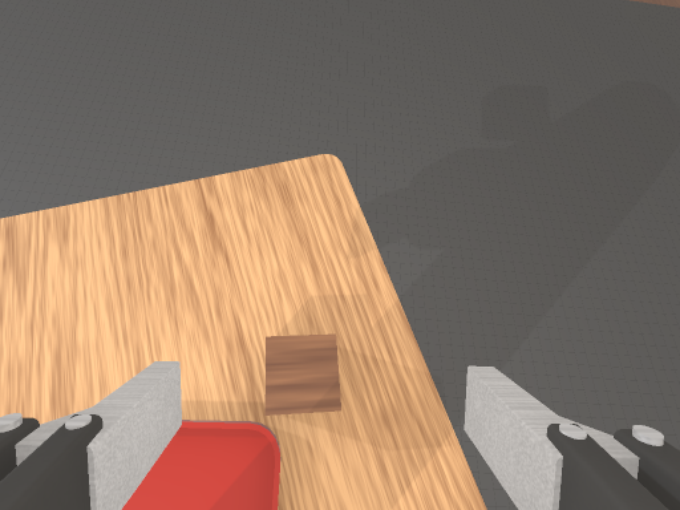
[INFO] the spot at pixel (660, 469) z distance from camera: 6.5 centimetres.
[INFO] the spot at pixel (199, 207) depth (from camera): 26.6 centimetres.
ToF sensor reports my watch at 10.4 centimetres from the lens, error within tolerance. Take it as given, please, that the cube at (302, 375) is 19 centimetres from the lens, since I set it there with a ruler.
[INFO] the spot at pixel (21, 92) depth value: 27.7 centimetres.
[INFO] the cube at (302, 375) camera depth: 19 centimetres.
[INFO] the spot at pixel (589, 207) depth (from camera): 33.1 centimetres.
